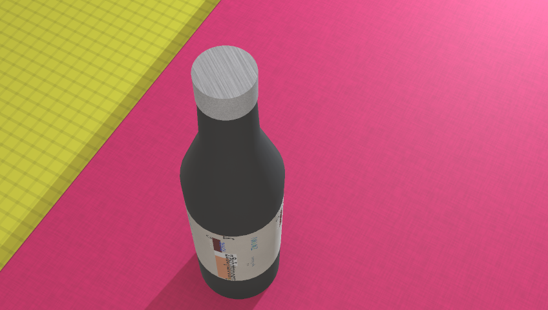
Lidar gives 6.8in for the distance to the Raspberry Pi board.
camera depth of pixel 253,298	18.7in.
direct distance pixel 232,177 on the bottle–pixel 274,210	1.9in.
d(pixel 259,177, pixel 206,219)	1.7in.
